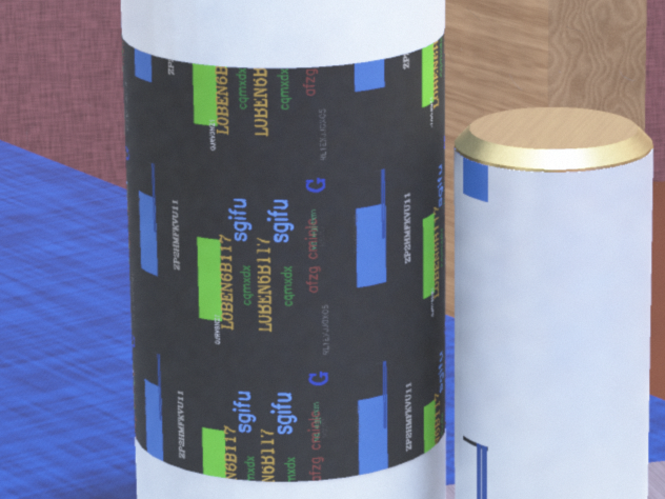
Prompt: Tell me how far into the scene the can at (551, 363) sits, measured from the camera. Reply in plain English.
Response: The camera sees the can at (551, 363) at a depth of 86 cm.

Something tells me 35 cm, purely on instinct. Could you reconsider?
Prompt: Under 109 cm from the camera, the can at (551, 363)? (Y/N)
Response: Y

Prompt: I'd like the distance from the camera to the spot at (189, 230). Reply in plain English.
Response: Measured from the camera, the spot at (189, 230) is 87 cm away.

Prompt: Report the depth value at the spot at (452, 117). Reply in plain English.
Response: The distance from the camera to the spot at (452, 117) is 242 cm.

